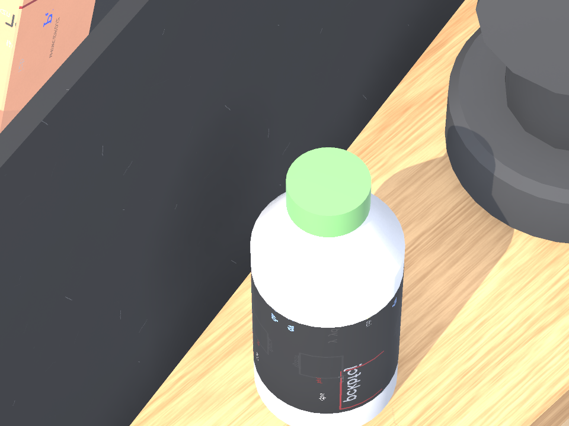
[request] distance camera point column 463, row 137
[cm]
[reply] Approx. 98.5 centimetres
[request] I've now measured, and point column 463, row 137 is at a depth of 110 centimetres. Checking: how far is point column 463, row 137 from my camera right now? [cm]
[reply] 110 centimetres
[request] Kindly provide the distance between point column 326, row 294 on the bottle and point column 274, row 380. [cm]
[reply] Approx. 7.7 centimetres
